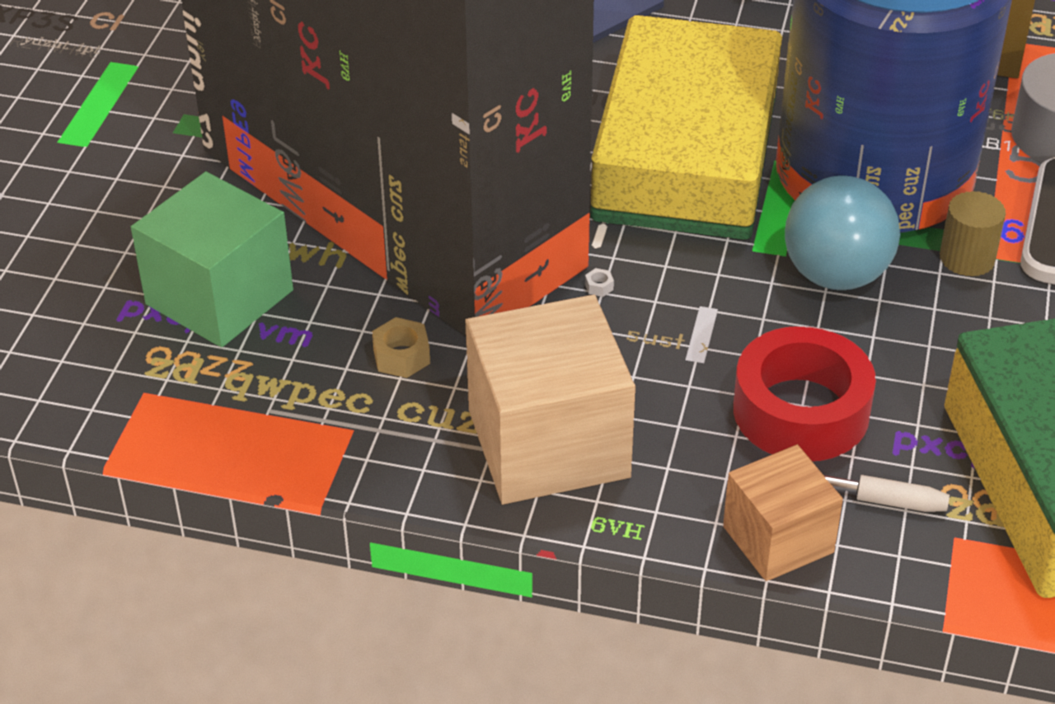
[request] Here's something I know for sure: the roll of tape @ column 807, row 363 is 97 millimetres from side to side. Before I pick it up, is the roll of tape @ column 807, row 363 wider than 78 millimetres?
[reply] yes
